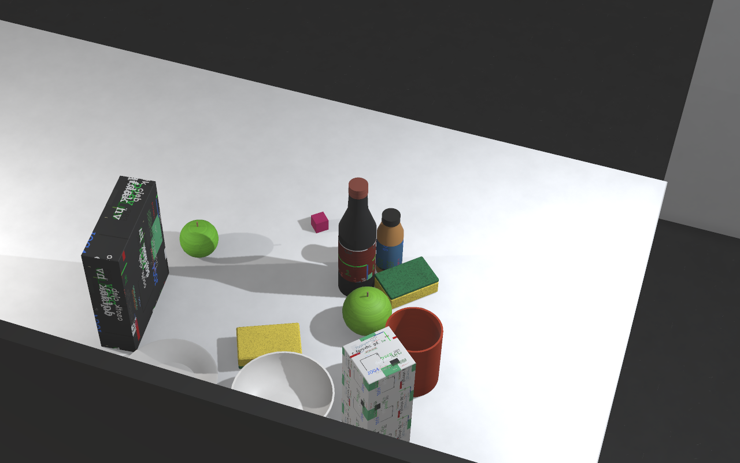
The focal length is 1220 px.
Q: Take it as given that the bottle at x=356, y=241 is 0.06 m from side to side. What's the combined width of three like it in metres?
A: 0.18 m.
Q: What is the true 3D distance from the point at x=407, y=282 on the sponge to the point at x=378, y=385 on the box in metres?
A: Approx. 0.38 m.
